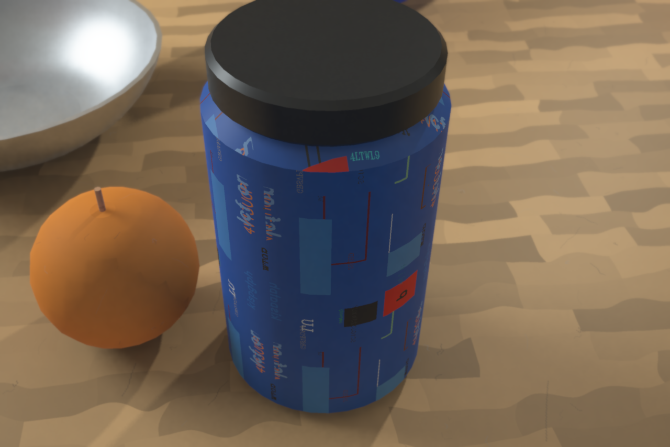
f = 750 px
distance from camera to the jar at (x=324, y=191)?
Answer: It's 8.4 in away.
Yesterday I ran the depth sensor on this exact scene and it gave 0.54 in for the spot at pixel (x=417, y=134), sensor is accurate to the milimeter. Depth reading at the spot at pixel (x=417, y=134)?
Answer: Roughly 8.6 in. The 0.54 in figure must have the wrong number or unit.
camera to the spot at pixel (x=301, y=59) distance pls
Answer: I'd say 8.4 in.
